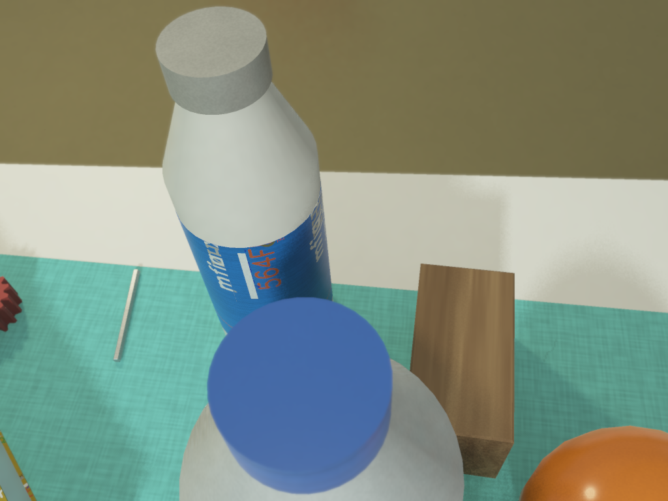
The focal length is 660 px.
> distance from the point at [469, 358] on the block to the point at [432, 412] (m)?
Estimated: 0.097 metres.
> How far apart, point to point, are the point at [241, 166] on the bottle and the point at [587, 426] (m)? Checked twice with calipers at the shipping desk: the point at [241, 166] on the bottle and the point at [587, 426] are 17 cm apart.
It's 0.17 metres, as stated.
